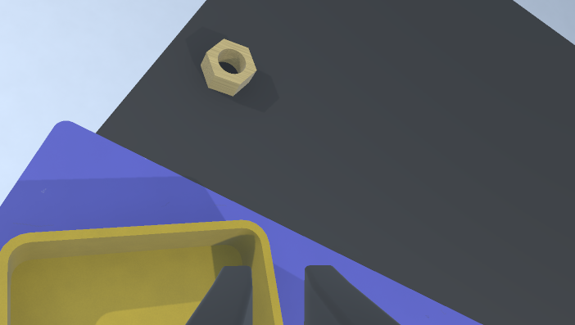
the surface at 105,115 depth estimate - 53.5 inches
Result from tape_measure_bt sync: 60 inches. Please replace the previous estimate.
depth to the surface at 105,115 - 60 inches
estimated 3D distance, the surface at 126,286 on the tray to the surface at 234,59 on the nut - 9.3 inches
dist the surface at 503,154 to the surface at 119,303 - 17.7 inches
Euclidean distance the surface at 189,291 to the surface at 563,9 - 107.4 inches
